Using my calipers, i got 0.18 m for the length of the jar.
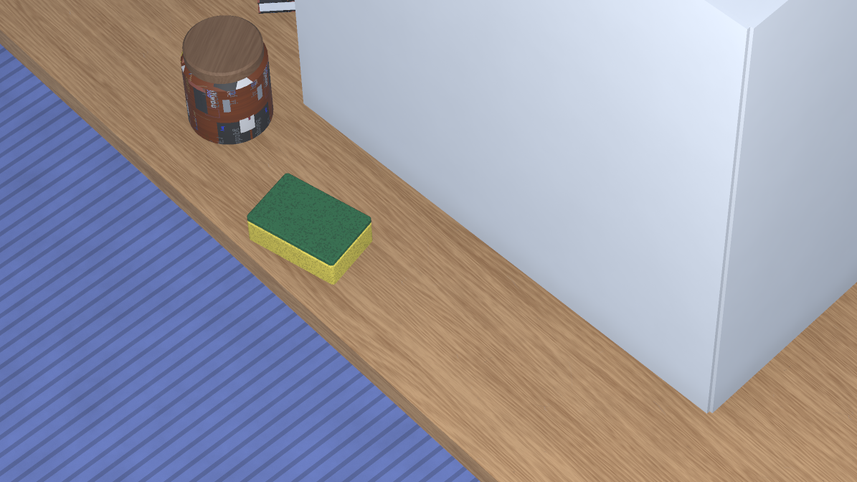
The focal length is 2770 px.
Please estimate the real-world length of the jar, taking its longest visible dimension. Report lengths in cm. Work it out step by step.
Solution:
True span: about 18.0 cm (from the question)
No estimate is needed, so the answer is 18.0 cm.
